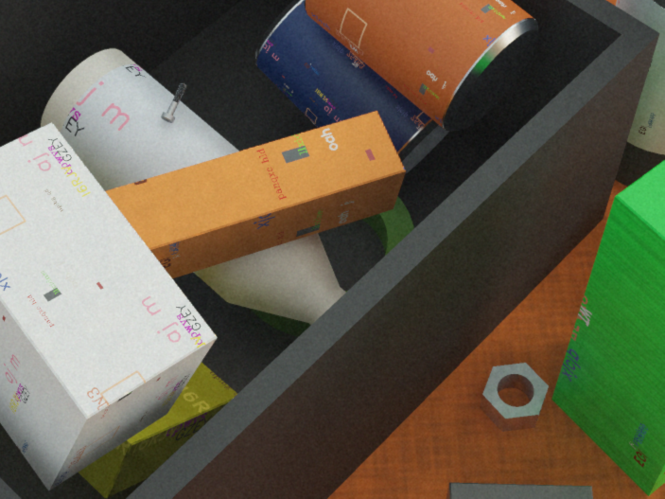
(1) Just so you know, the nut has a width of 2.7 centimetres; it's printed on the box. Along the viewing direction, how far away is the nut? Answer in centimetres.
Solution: The camera is 65.4 centimetres from the nut.
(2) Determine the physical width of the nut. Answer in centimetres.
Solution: 2.7 centimetres
